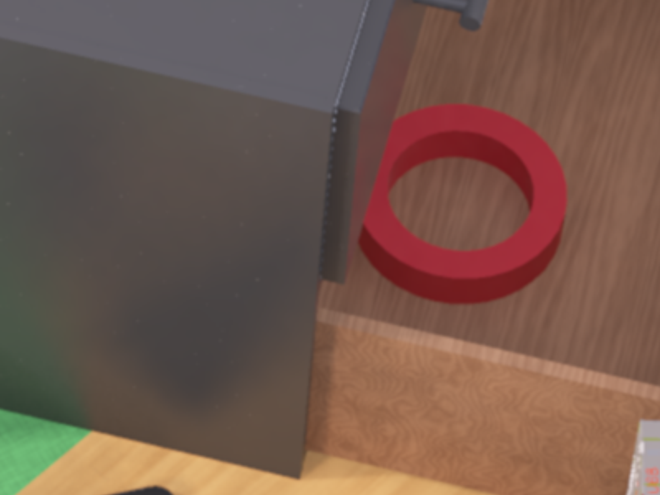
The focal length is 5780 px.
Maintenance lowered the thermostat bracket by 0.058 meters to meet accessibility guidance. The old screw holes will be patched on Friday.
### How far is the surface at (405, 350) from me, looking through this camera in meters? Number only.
2.8

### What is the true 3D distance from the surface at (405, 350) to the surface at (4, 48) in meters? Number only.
0.3

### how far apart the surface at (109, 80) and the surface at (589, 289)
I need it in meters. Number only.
0.4

